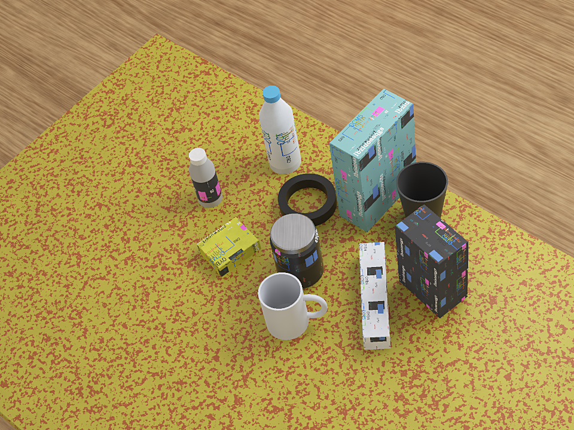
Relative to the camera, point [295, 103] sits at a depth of 3.04 m.
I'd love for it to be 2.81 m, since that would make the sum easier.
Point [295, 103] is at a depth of 3.04 m.
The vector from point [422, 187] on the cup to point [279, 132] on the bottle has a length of 0.27 m.
